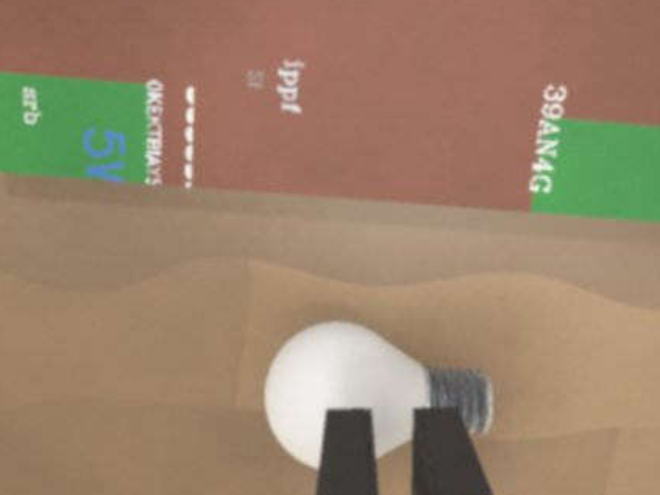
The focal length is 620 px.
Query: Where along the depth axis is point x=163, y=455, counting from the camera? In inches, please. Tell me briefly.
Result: Somewhere near 7.5 inches.
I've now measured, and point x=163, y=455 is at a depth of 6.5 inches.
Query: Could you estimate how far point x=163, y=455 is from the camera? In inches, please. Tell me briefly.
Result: It's 6.5 inches away.
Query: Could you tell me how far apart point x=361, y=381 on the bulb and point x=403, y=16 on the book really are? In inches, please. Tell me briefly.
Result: I get 2.8 inches.
